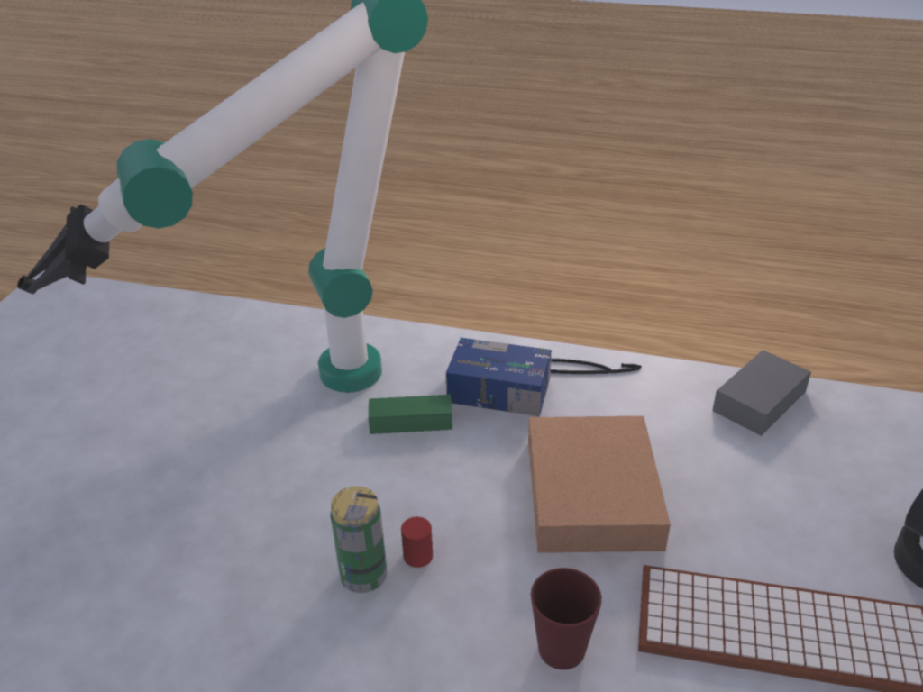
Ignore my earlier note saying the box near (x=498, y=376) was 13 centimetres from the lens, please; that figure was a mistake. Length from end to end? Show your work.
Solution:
Depth ≈ 146.2 cm
Endpoints: (447, 369), (548, 383)
Apparent span = √((548 − 447)² + (383 − 369)²) = 102 px
Focal length ≈ 900 px
Physical span = depth × apparent span / focal length = 146.2 × 102 / 900 = 16.6 cm
